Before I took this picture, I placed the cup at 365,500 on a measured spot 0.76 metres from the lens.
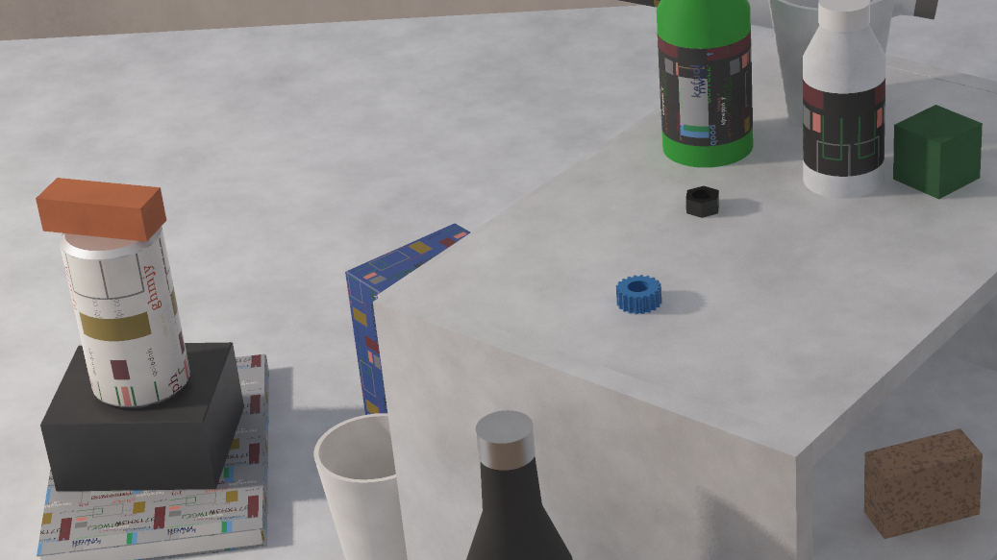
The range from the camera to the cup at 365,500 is 0.76 metres.
